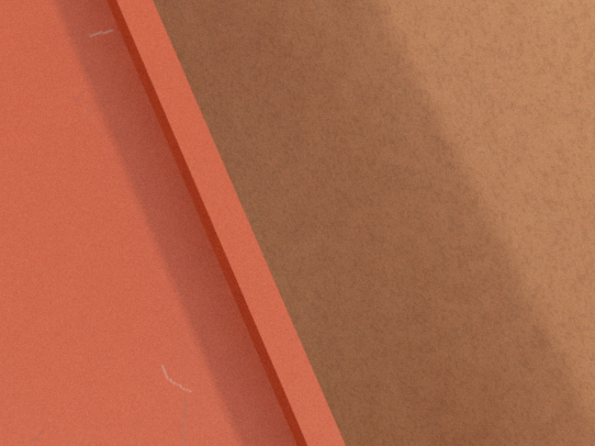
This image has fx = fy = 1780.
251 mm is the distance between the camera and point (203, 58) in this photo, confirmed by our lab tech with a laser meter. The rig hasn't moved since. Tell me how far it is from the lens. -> 251 mm
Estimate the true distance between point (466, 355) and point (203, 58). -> around 58 mm
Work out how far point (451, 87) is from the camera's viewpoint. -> around 207 mm
